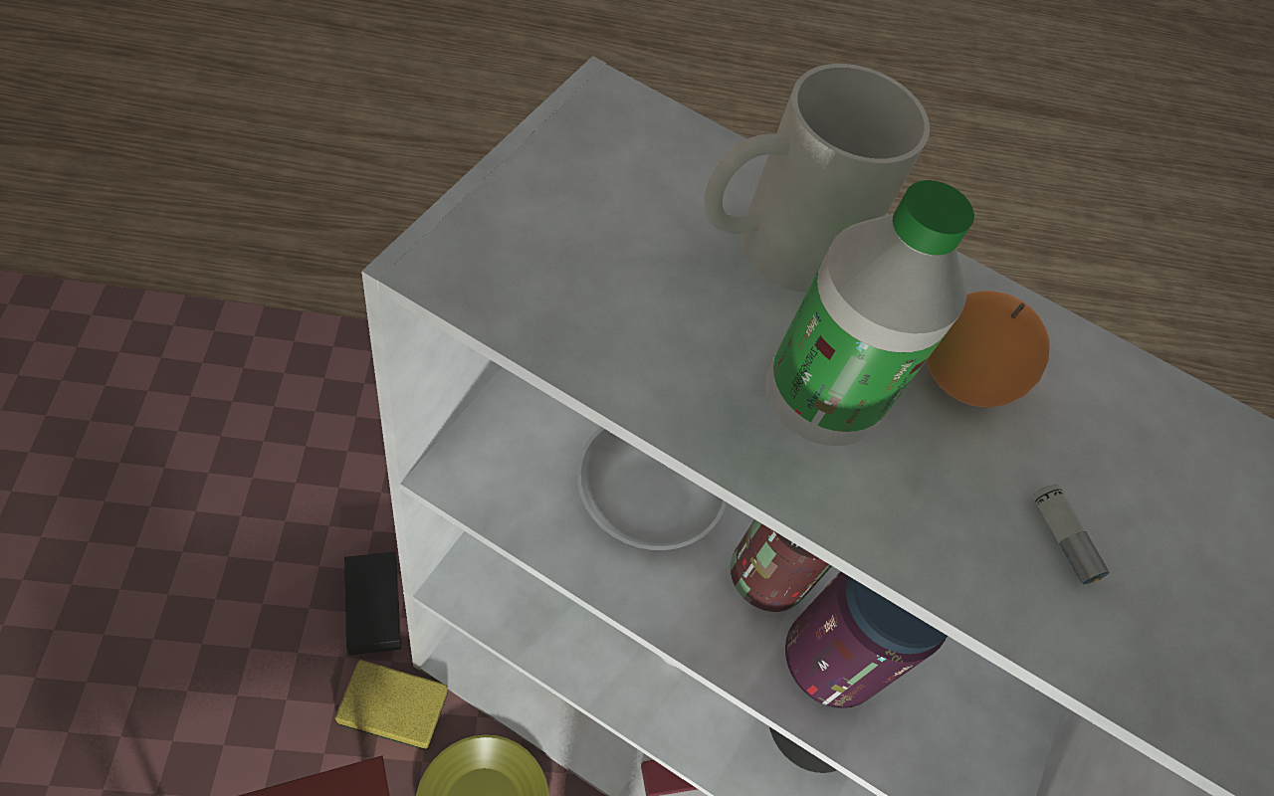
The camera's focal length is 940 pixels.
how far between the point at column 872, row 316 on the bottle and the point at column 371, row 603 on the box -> 865 mm
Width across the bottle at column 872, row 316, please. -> 63 mm
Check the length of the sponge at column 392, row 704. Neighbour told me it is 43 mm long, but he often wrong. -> 109 mm
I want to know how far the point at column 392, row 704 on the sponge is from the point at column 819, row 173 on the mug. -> 833 mm
